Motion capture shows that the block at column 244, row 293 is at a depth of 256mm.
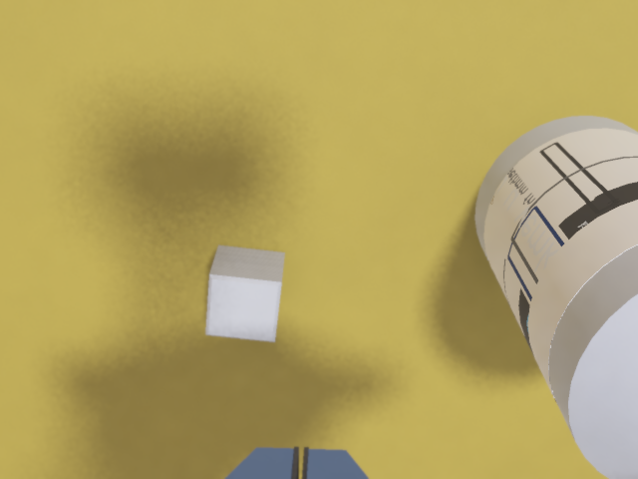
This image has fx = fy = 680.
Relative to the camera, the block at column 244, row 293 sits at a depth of 256mm.
